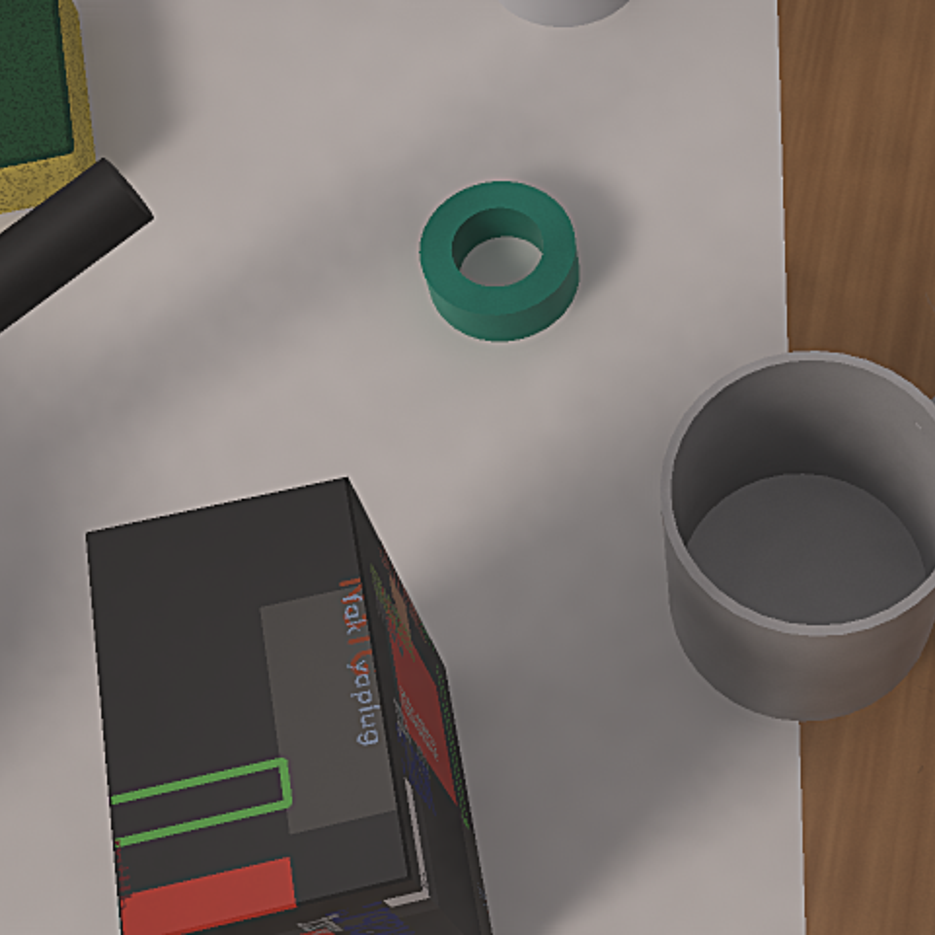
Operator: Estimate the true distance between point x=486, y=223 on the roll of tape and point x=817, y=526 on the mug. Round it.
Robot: I'd say 16 cm.
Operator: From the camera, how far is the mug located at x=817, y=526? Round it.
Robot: It's roughly 55 cm from the lens.
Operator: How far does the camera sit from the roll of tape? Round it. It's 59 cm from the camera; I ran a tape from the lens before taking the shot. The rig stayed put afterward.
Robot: 59 cm, going by the figure you gave.
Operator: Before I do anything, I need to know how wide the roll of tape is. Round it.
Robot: 5 cm
